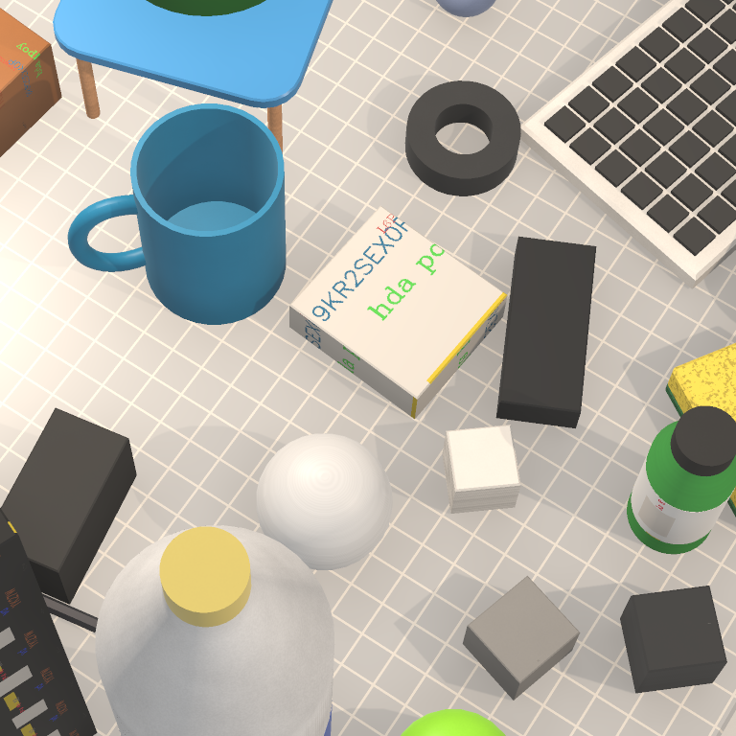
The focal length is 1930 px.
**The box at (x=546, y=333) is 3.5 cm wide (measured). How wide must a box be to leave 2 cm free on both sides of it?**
7.5 cm.

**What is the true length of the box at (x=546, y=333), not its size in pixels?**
8.2 cm.

